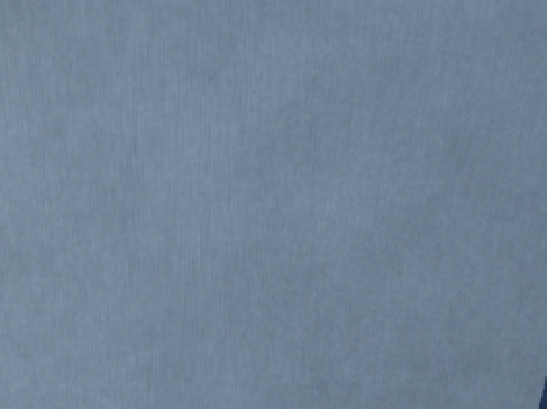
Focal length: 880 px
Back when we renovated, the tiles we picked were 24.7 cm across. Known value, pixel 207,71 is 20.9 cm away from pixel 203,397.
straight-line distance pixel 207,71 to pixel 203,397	20.9 cm.
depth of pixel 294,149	46.5 cm.
